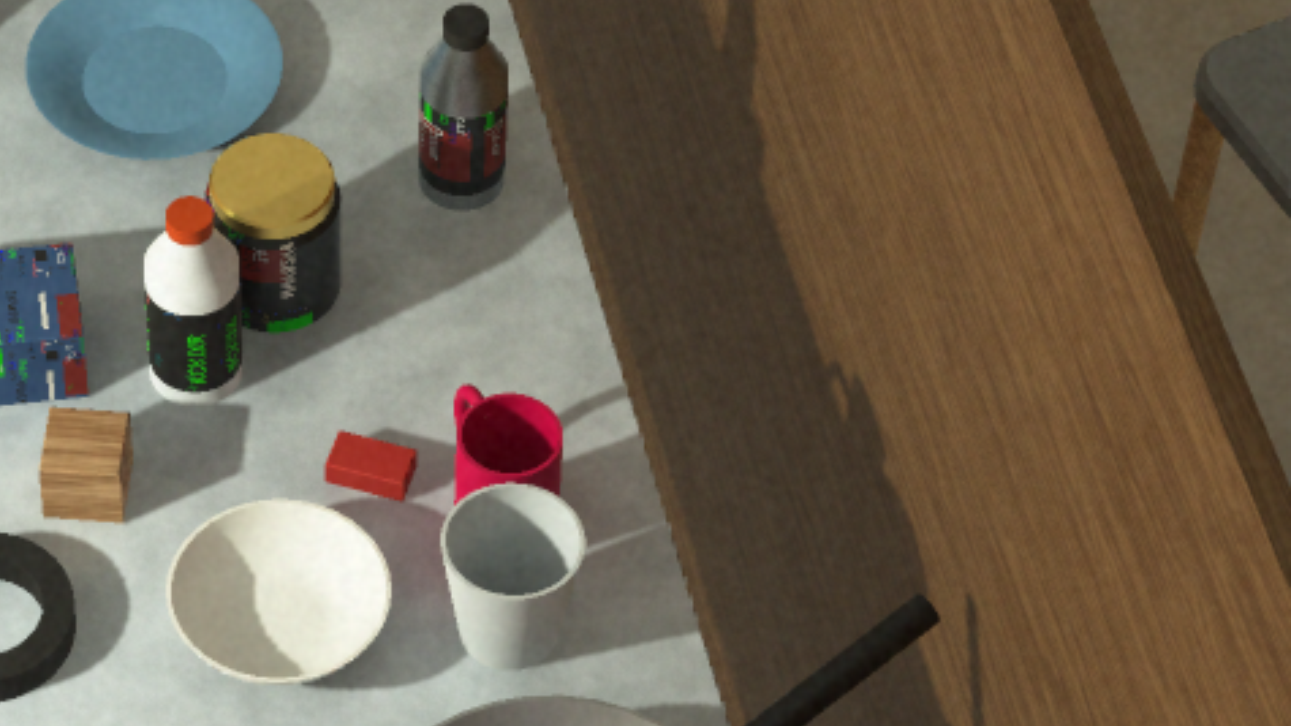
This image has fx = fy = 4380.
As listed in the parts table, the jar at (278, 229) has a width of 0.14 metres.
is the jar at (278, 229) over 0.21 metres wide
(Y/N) N
